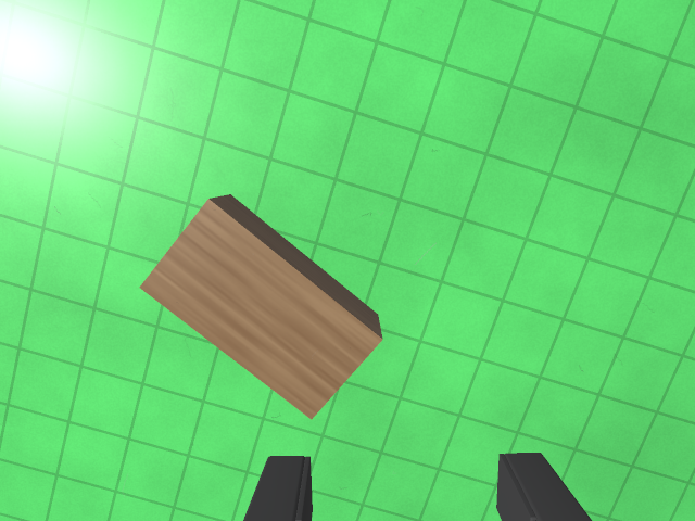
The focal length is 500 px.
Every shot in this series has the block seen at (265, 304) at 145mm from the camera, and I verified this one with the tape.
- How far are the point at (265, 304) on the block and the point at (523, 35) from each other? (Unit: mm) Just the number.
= 116
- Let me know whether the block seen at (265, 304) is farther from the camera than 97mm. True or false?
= true
